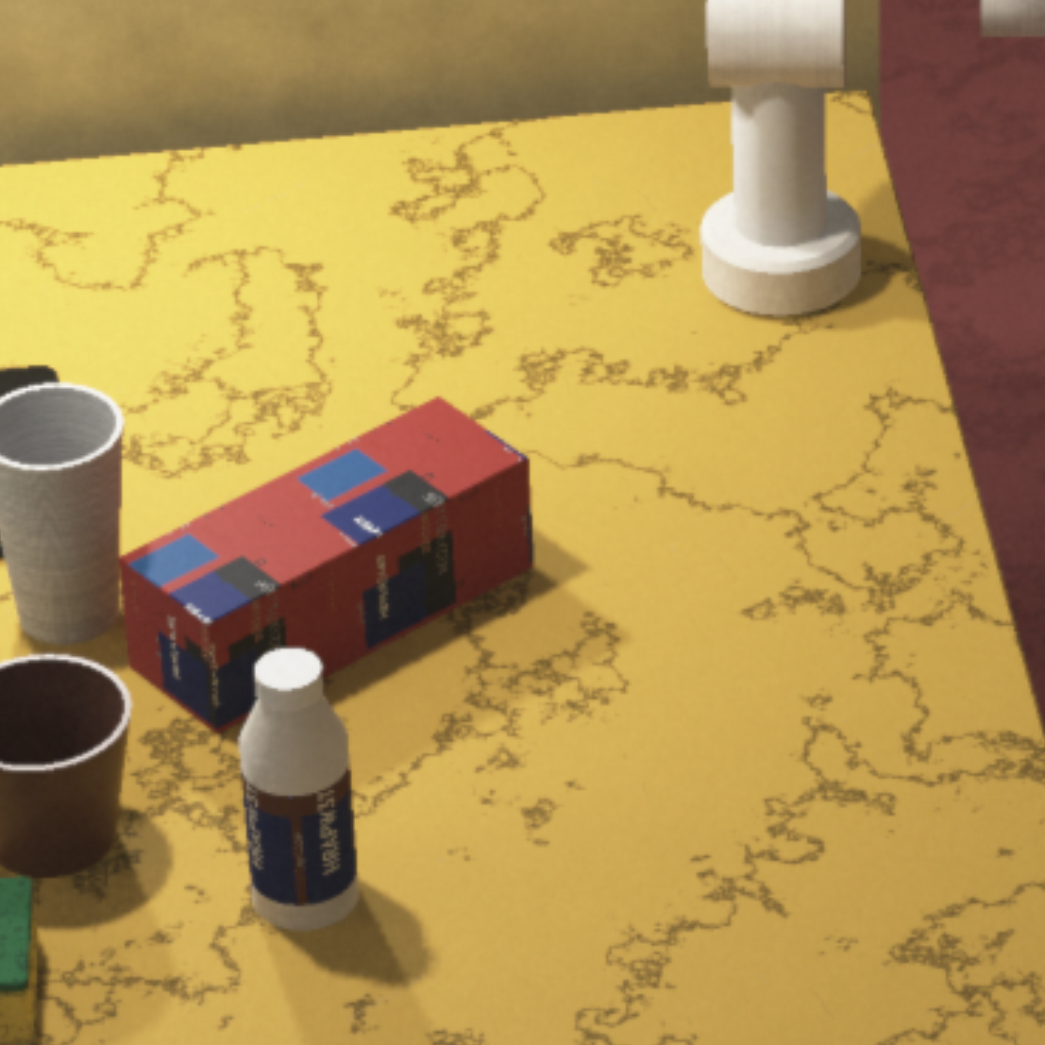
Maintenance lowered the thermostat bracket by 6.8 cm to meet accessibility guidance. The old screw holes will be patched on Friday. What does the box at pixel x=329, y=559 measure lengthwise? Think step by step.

Distance: about 307.3 cm
Edges: (130, 664), (527, 464)
Size in the image = sqrt((527 - 130)^2 + (664 - 464)^2) = 445 px
Focal length: about 6310 px
Actual size = distance * size in the image / focal length = 307.3 * 445 / 6310 = 21.7 cm
